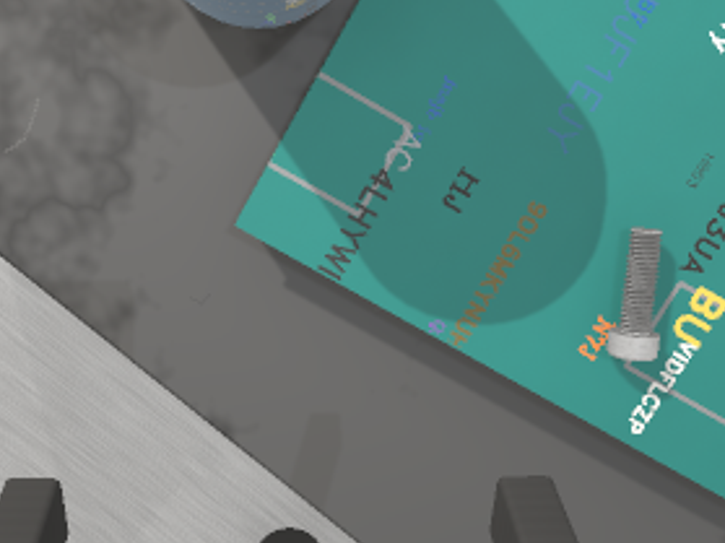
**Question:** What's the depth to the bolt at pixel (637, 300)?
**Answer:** 11 inches

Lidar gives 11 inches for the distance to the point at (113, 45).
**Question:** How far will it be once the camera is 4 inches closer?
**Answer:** 7 inches

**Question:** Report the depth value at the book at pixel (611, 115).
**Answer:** 10.9 inches

